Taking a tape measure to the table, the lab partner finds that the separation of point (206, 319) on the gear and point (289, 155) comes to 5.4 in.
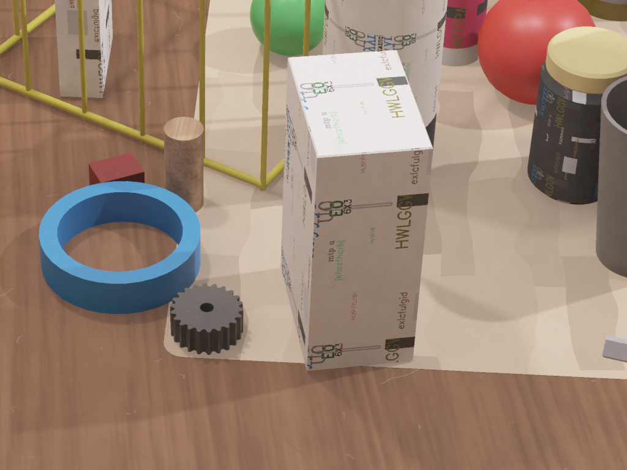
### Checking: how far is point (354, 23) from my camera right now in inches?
60 in

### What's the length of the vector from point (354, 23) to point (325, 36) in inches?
1.9 in

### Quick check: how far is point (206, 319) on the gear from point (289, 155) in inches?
5.4 in

